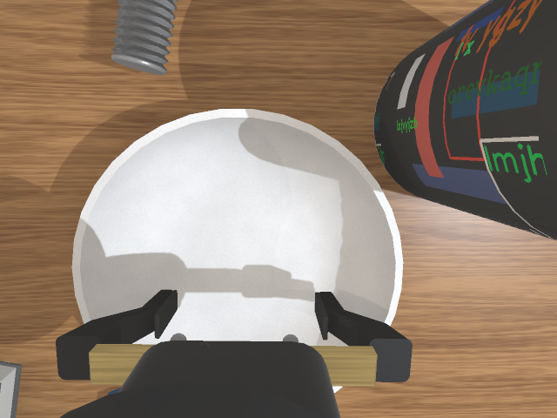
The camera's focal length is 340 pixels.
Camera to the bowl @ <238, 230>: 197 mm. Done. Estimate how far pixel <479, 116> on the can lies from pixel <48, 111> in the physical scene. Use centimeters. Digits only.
20.7
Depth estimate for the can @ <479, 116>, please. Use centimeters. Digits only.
9.6
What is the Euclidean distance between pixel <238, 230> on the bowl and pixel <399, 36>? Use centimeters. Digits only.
14.1
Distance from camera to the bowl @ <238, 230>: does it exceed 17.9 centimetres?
Yes
